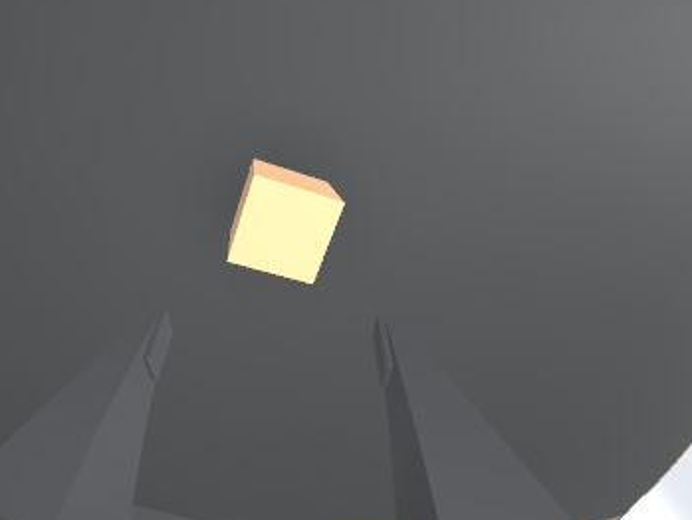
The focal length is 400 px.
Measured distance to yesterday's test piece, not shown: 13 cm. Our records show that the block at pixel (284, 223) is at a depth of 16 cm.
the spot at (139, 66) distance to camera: 15 cm
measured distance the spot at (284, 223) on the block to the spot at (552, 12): 20 cm
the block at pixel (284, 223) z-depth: 16 cm
